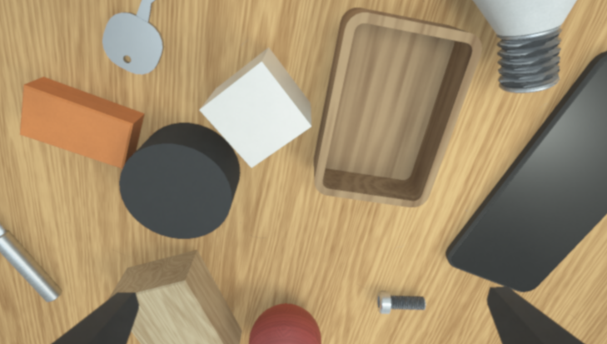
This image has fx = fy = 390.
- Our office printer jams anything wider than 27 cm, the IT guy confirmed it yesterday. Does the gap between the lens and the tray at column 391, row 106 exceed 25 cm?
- no
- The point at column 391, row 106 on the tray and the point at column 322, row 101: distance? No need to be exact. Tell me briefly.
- Around 4 cm.
